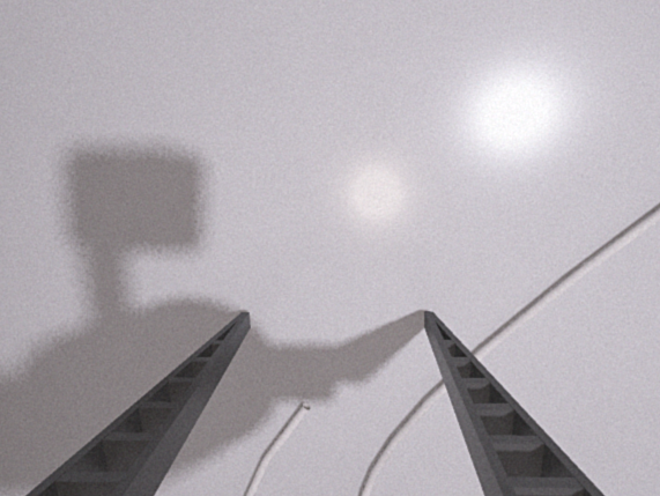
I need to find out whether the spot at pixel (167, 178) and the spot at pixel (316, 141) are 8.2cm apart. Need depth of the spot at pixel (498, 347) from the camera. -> Around 16.5cm
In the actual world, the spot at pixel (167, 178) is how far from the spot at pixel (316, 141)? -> Around 6.3cm
